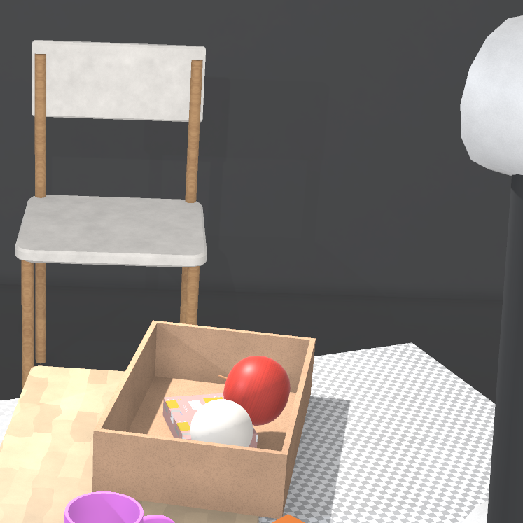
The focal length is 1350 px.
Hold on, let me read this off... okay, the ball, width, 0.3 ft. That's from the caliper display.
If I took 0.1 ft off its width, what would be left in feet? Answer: Going by the figure you gave, it's 0.2 ft.
